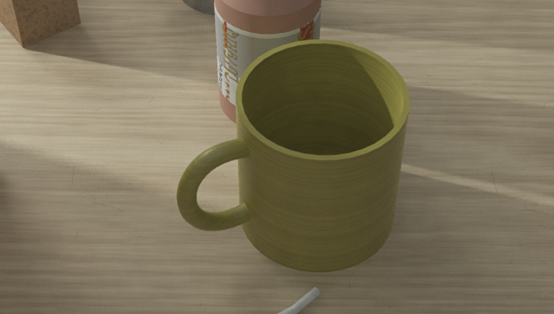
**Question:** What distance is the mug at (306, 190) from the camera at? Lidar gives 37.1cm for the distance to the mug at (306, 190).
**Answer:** 37.1cm

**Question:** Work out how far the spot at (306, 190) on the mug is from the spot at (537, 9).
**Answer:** 21.1cm

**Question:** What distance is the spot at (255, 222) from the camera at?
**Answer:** 40.3cm

